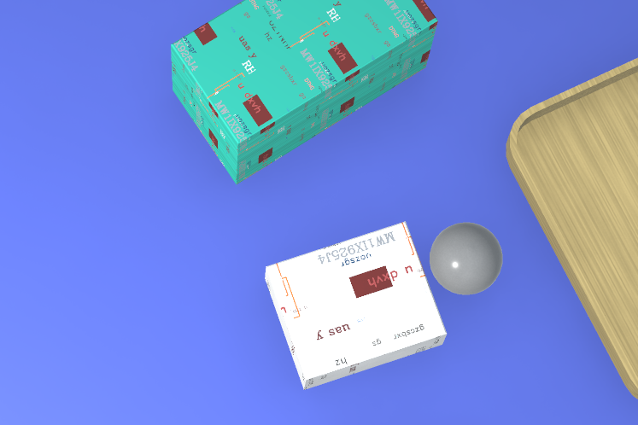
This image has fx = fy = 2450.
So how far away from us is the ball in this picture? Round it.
132 centimetres.

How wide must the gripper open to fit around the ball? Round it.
4 centimetres.

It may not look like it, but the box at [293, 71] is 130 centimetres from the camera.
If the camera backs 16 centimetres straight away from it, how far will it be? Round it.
146 centimetres.

